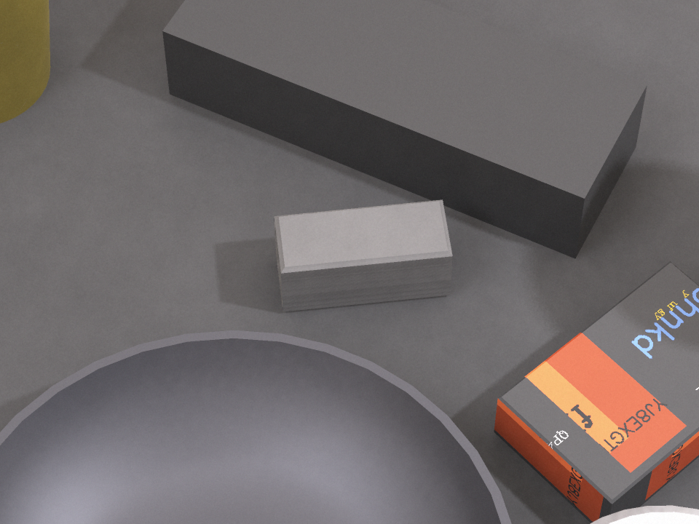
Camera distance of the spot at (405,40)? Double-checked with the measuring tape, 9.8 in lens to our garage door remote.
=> approx. 29.2 in
